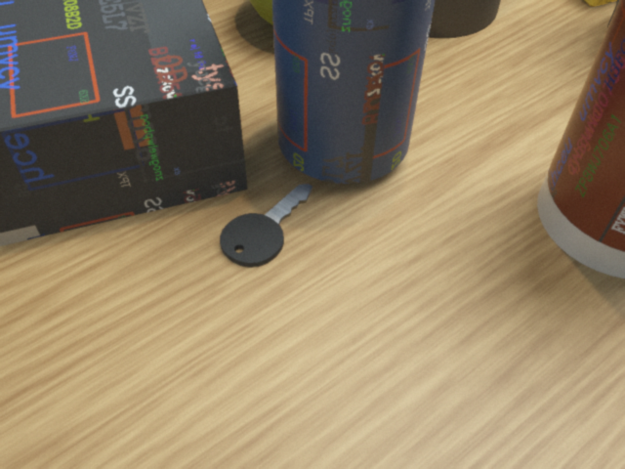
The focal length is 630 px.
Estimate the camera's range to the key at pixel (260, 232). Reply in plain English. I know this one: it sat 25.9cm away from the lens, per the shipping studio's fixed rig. The key at pixel (260, 232) sits 25.9cm from the camera.
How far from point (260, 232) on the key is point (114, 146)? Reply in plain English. The 3D distance between point (260, 232) on the key and point (114, 146) comes to 6.5cm.
